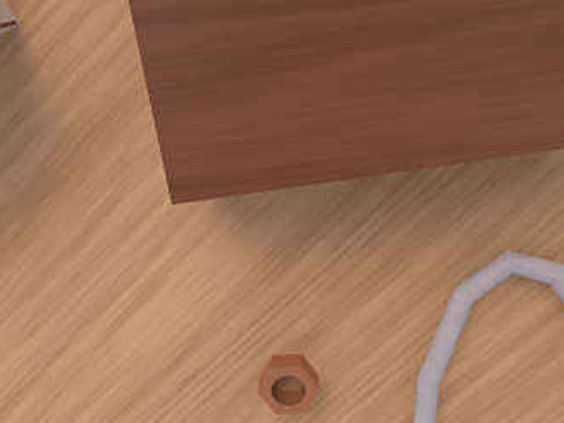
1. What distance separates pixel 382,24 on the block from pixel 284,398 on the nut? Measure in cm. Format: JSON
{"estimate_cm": 9.7}
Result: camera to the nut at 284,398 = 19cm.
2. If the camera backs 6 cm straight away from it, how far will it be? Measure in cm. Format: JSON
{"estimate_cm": 25}
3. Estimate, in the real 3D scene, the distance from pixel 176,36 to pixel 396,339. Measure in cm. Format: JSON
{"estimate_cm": 9.2}
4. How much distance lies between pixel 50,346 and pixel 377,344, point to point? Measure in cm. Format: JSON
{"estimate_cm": 8}
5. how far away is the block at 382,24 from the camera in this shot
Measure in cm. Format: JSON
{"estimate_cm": 13.6}
